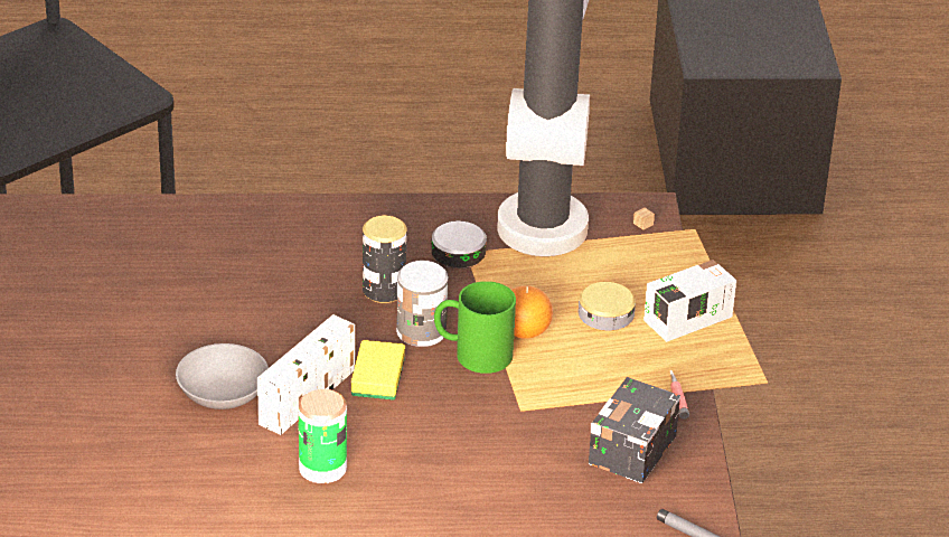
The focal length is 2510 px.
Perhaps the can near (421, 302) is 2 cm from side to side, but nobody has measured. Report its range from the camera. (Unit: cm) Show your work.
Real span ≈ 6.2 cm
Opposite edges: (397, 303), (439, 303)
Span in pixels = 439 - 397 = 42 px
Depth = focal length · real span / span in pixels = 2510 · 6.2 / 42 = 370.5 cm
